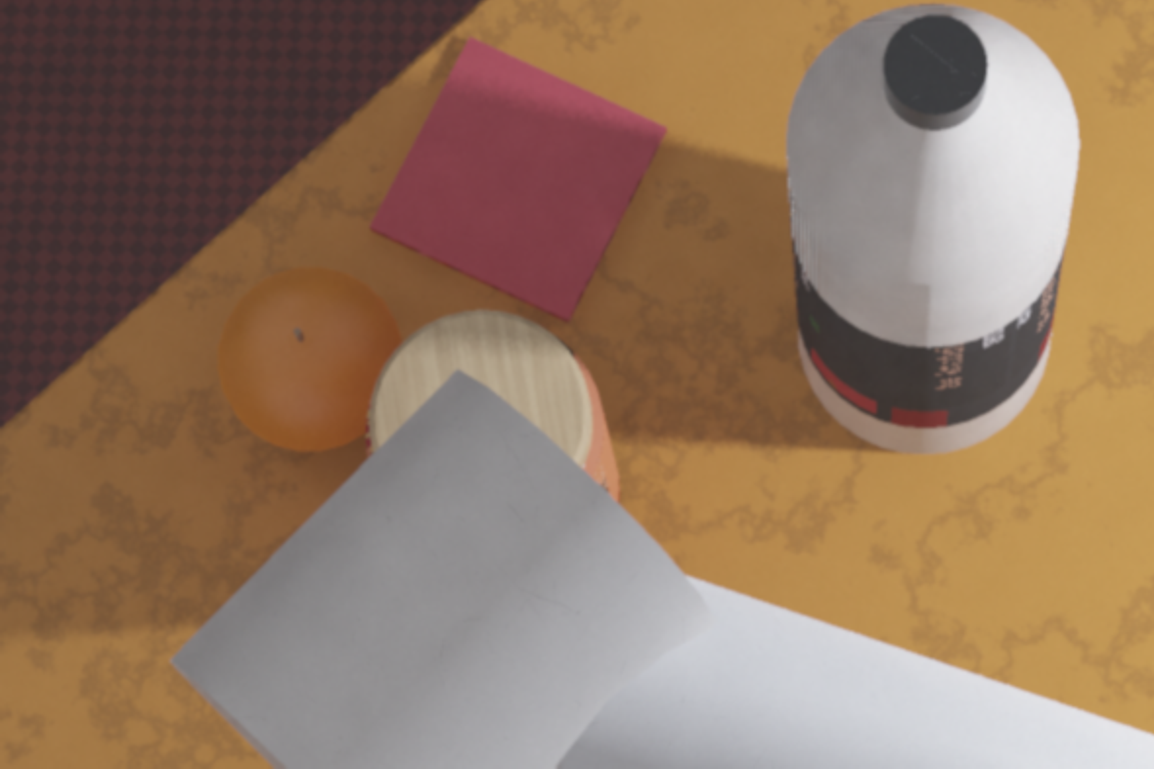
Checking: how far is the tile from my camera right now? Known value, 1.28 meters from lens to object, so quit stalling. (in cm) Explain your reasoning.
Distance ≈ 128.0 cm, as given
There's nothing to calculate: the depth is 128.0 cm.
